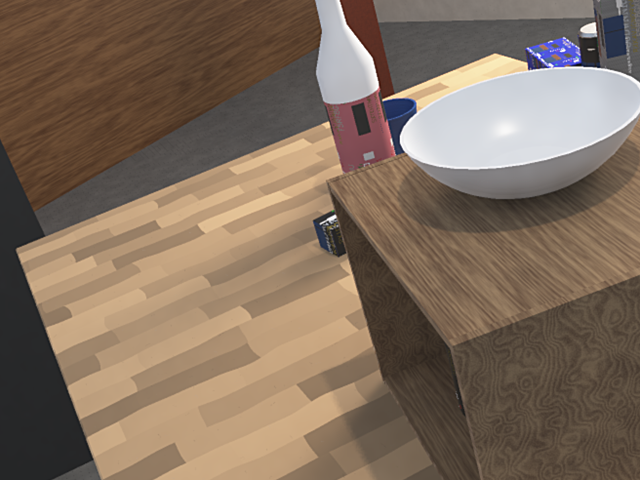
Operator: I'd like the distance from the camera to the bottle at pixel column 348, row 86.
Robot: 1217 millimeters
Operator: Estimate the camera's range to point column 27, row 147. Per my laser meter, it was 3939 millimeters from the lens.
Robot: 3939 millimeters
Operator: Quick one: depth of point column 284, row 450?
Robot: 876 millimeters
